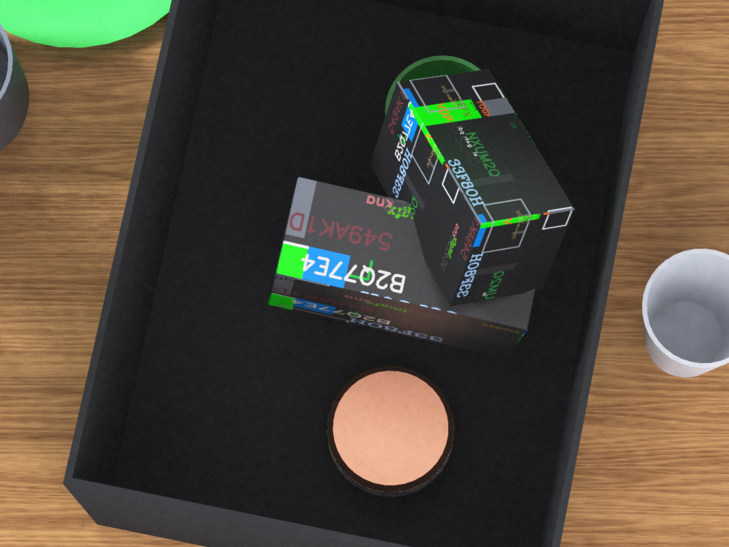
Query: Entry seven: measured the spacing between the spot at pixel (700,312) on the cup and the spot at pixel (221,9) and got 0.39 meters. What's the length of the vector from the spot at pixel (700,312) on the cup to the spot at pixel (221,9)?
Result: 0.39 meters
